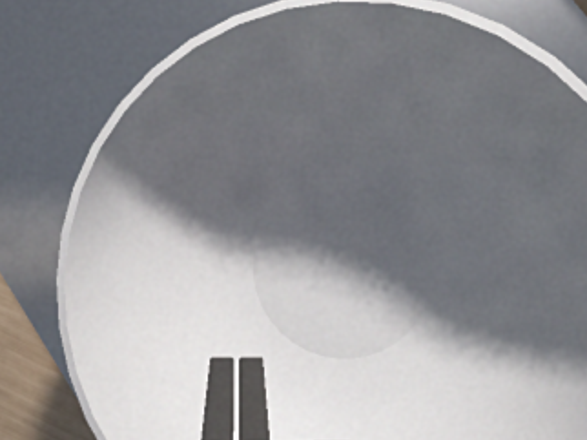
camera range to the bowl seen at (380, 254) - 20 centimetres.
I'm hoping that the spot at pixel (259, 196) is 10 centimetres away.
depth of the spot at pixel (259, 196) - 21 centimetres.
